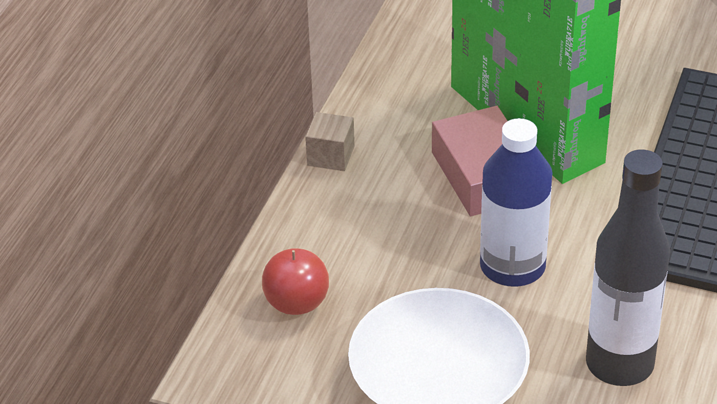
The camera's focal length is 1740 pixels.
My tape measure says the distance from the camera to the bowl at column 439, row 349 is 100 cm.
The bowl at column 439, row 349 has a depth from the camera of 100 cm.
